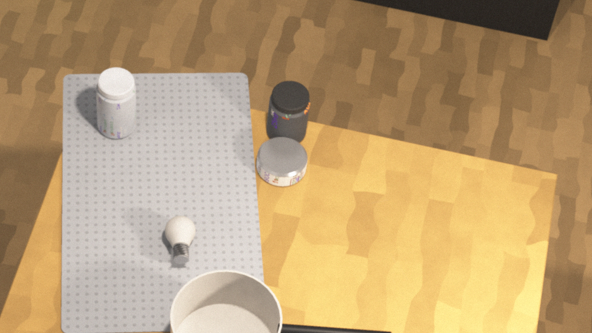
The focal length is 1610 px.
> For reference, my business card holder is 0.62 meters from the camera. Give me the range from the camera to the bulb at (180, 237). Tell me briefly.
About 2.58 meters from the camera.
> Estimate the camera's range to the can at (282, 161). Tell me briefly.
2.7 meters or so.
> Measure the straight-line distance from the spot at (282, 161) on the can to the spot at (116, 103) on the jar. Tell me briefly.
Approximately 0.29 meters.
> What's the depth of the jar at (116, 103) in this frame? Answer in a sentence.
I'd estimate 2.66 meters.
